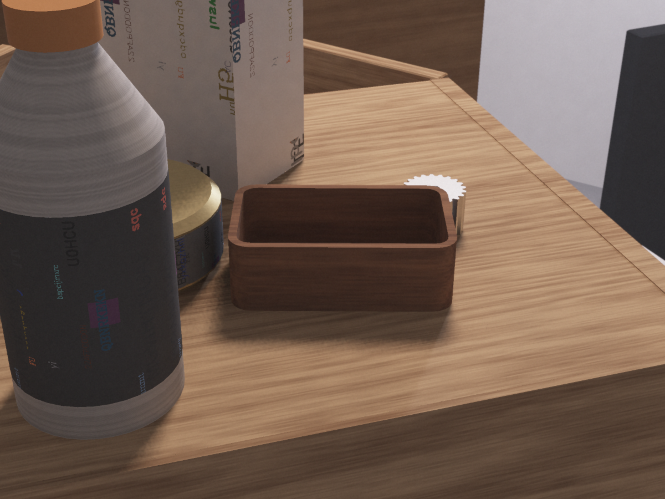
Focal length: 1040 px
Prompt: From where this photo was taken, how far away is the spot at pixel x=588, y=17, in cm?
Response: 318.1 cm

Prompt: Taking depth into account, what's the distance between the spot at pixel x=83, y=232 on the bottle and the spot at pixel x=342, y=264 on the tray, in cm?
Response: 13.4 cm

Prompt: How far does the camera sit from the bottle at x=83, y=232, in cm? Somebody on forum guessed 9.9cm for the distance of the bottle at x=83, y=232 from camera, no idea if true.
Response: 33.6 cm

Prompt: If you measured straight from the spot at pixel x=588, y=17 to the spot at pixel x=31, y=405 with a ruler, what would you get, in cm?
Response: 304 cm

